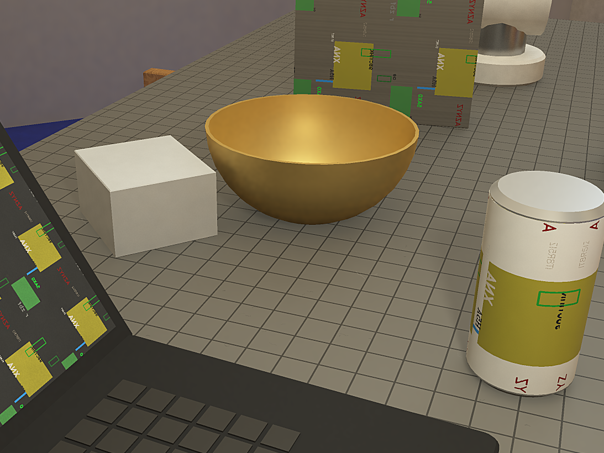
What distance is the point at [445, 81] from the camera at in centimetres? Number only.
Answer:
90
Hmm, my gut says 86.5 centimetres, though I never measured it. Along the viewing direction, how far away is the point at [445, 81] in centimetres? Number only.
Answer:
90
